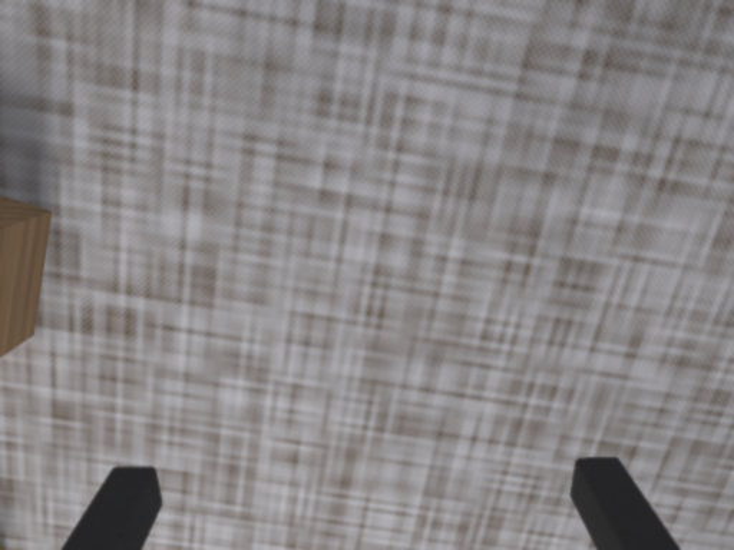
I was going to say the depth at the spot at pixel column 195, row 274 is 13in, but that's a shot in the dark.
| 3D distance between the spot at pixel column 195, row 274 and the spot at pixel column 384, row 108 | 3in. |
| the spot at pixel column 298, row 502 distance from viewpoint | 7.4in. |
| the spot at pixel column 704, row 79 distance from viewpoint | 5.6in. |
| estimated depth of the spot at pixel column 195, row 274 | 6.3in. |
